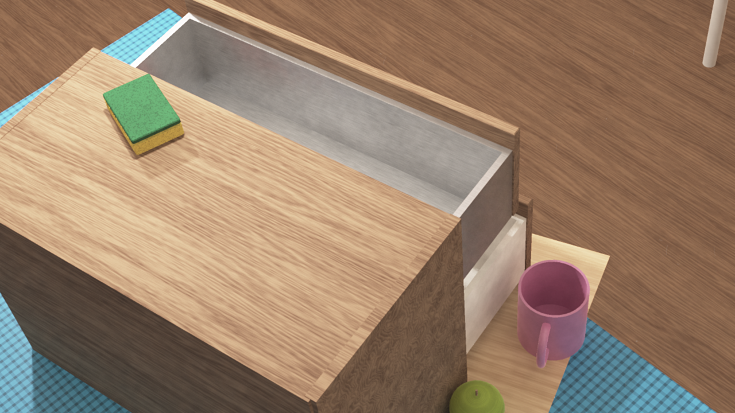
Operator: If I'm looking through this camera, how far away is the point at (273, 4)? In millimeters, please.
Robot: 2786
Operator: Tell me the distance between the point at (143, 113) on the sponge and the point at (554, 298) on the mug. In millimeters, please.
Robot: 552
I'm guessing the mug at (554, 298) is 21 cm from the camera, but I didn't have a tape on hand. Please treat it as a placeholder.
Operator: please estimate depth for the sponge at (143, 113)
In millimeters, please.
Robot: 1216
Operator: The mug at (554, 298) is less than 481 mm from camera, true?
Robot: no
